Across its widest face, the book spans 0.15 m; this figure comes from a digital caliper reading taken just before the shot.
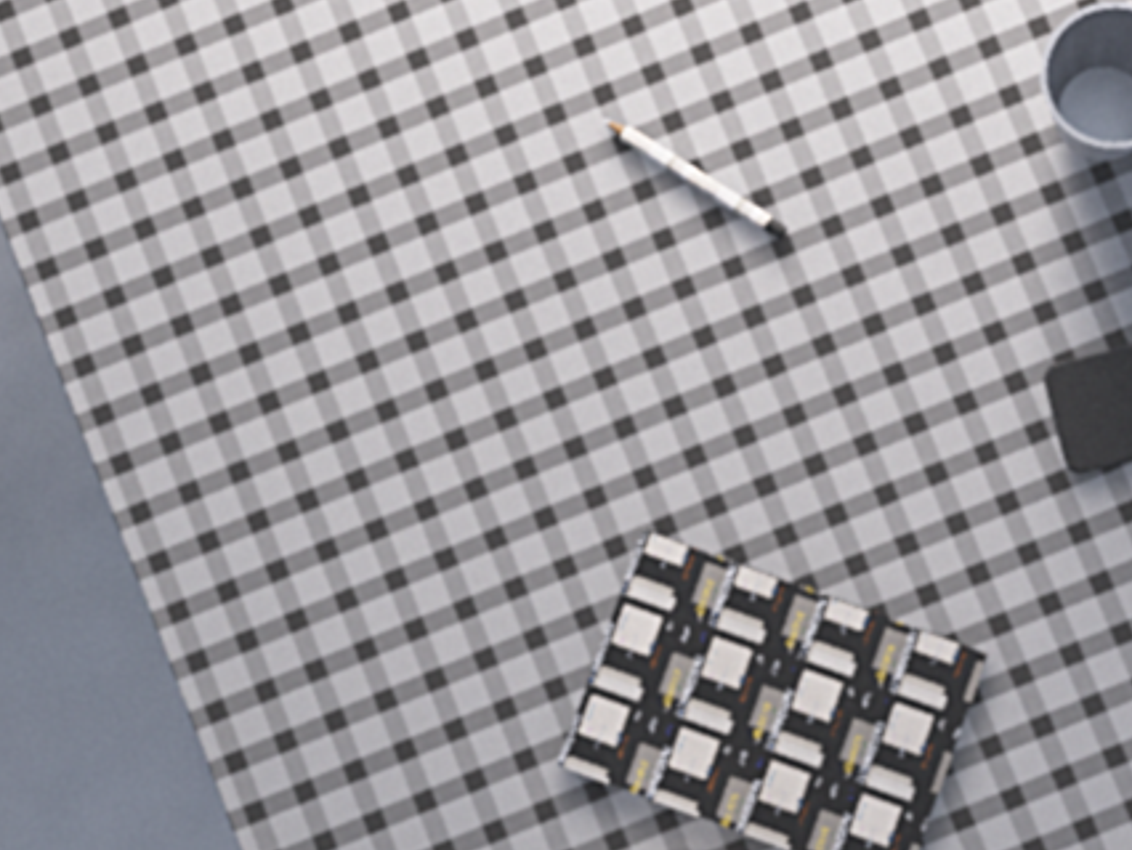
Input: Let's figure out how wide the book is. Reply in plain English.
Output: I'll go with the given 0.15 m.
